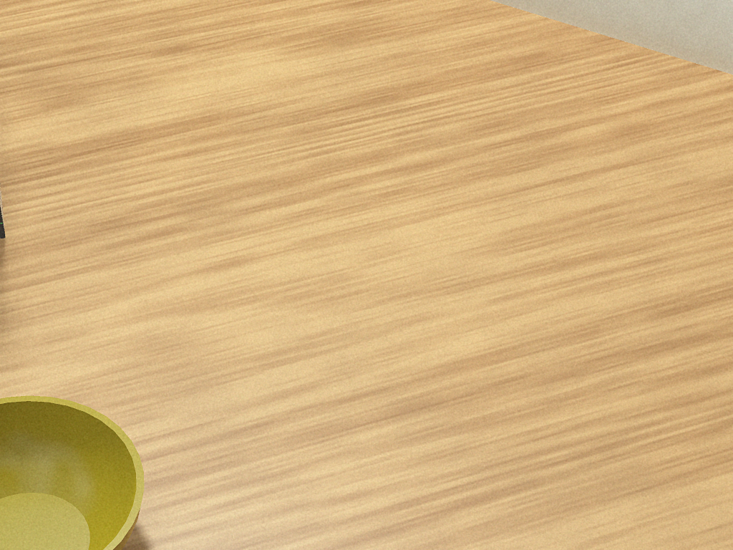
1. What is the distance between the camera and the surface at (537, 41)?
95.1 cm
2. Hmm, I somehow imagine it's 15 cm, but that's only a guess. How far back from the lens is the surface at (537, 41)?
95.1 cm
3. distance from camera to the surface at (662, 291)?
80.6 cm
